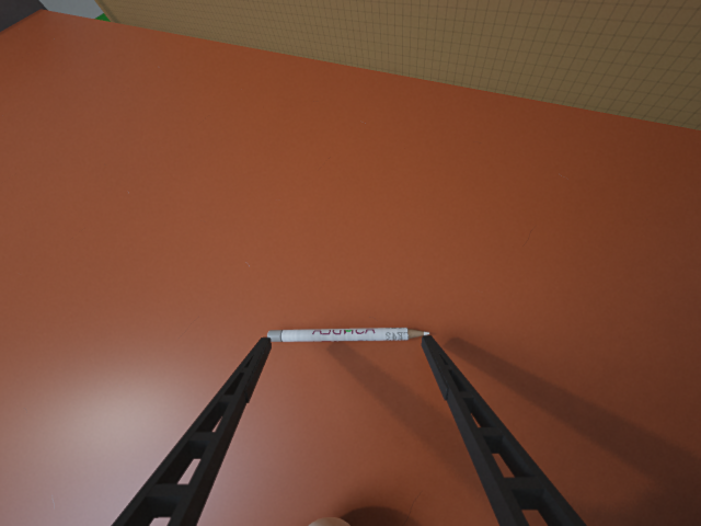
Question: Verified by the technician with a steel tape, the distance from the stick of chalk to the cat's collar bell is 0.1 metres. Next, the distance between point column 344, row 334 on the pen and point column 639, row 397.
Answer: 0.163 metres

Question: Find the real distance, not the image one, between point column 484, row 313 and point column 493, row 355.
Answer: 0.026 metres

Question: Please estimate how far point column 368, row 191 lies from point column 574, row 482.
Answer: 0.223 metres

